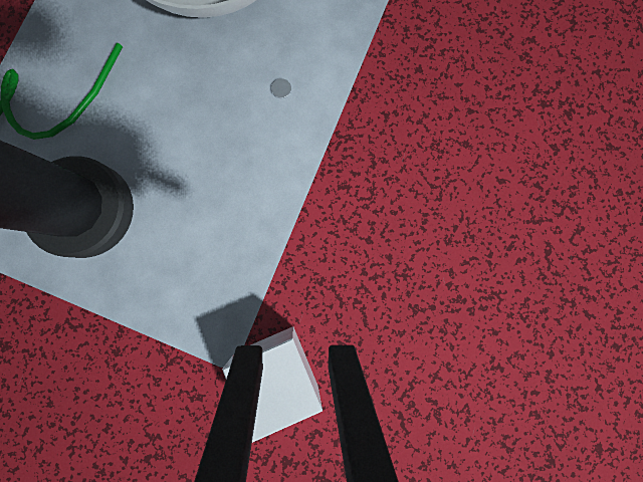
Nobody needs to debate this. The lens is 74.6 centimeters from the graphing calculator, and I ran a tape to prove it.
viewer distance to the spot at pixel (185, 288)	28.8 centimeters
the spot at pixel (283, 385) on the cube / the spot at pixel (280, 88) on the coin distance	26.1 centimeters
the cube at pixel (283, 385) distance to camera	23.4 centimeters
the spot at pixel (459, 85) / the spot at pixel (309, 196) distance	18.2 centimeters
